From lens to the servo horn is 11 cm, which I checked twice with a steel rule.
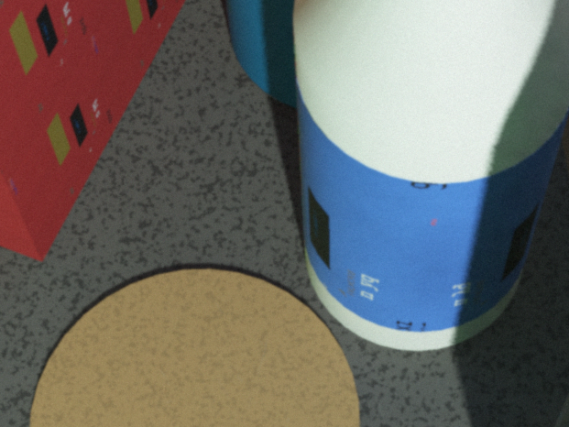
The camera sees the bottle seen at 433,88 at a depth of 29 cm.
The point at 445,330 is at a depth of 40 cm.
